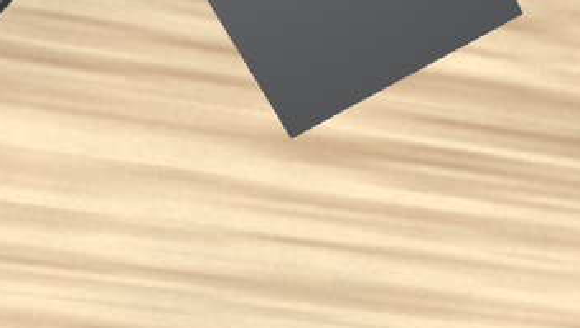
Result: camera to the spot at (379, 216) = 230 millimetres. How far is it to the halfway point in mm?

115 millimetres

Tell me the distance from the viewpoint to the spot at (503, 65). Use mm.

217 millimetres

